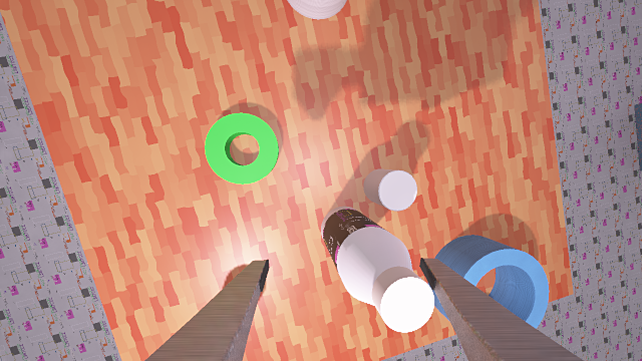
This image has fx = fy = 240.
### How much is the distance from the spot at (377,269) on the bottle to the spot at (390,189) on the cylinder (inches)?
around 3.9 inches

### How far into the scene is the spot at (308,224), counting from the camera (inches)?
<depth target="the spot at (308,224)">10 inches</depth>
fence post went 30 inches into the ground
10 inches

